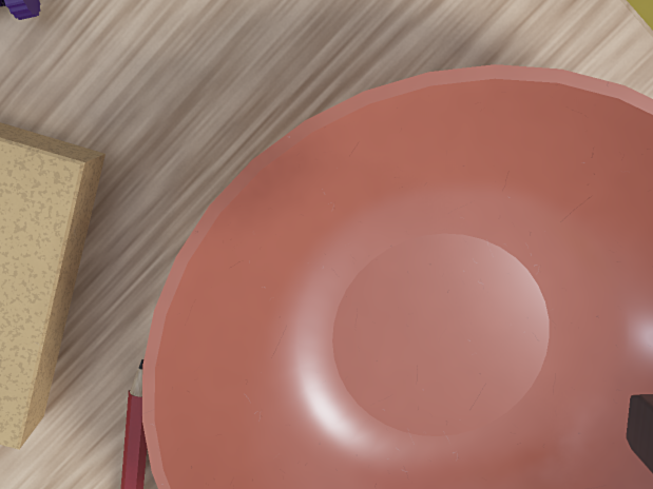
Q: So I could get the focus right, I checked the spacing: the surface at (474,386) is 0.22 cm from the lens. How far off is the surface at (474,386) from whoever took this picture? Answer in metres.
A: That 0.22 cm doesn't fit this picture. I'd estimate 0.221 metres.
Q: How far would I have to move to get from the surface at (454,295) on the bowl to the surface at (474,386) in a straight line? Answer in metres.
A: 0.032 metres
